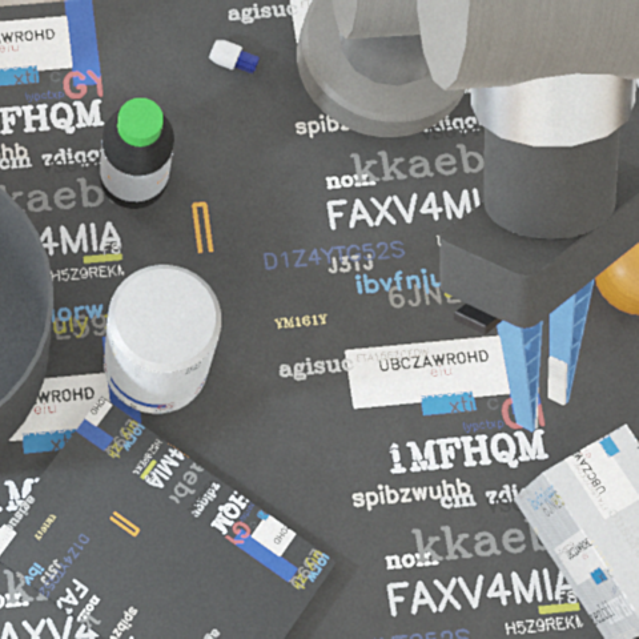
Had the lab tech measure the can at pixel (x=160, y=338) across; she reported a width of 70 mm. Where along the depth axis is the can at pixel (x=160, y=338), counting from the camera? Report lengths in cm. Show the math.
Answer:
Physical span = 7.0 cm (your figure)
Edges: (106, 333), (215, 344)
Span in the image = sqrt((215 - 106)^2 + (344 - 333)^2) = 110 px
Focal length: about 1800 px
Distance = focal length * physical span / span in the image = 1800 * 7.0 / 110 = 114.5 cm
